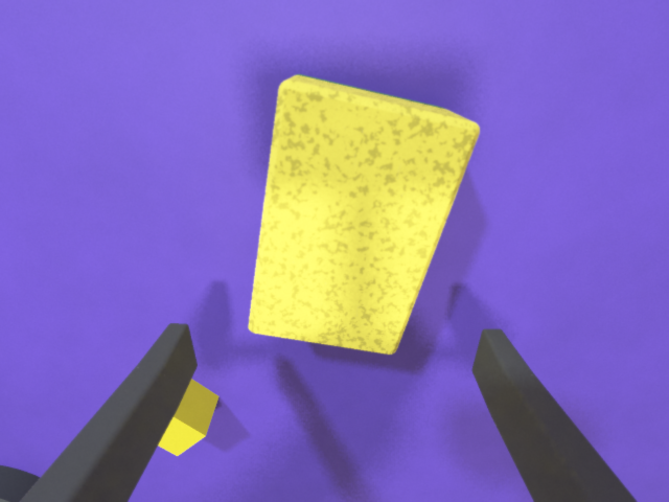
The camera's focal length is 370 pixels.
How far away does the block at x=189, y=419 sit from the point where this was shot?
18 cm or so.
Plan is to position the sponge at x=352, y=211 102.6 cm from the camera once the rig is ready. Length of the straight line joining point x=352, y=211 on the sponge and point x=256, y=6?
They're about 7.4 cm apart.
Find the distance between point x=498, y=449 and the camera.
Around 22.5 cm.
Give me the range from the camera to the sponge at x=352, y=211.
Somewhere near 11.2 cm.
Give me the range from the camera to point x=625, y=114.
13.4 cm from the camera.
